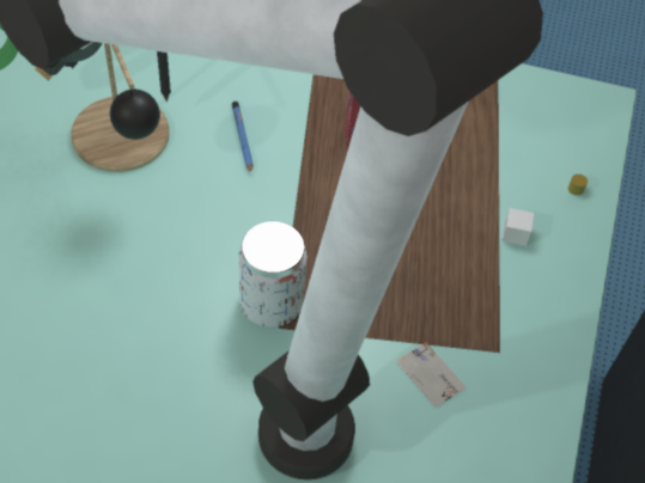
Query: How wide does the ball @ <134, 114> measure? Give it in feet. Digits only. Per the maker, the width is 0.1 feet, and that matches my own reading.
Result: 0.1
